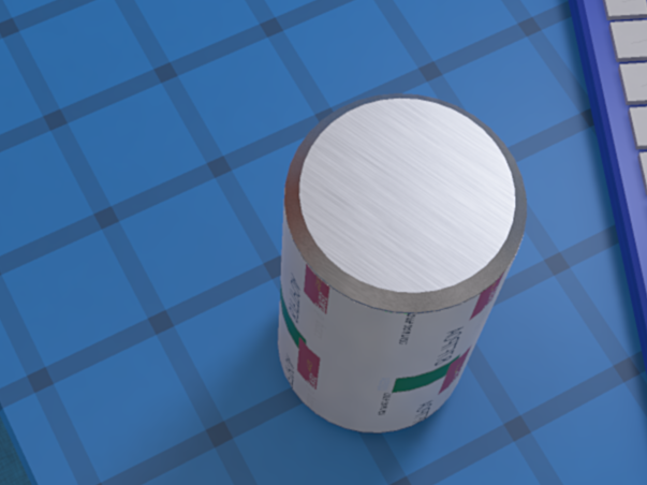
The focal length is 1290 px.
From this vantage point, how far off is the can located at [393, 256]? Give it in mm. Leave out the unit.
337
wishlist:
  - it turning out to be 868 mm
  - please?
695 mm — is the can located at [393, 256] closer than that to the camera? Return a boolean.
True
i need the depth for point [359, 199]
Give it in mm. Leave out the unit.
344
